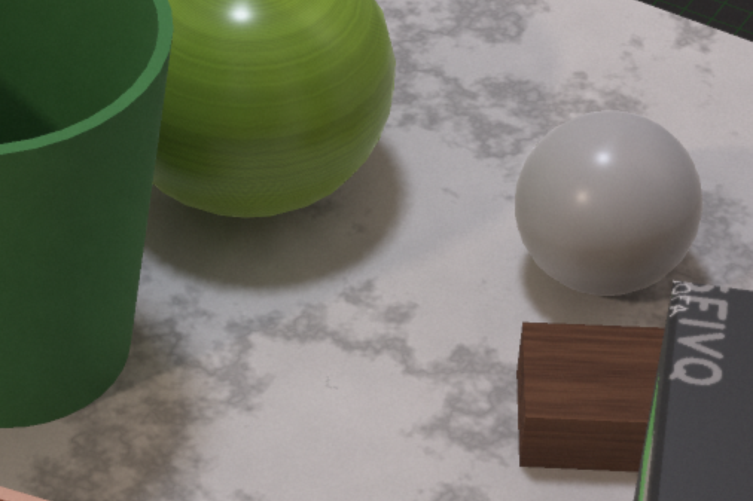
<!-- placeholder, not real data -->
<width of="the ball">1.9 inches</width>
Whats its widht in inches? 1.6
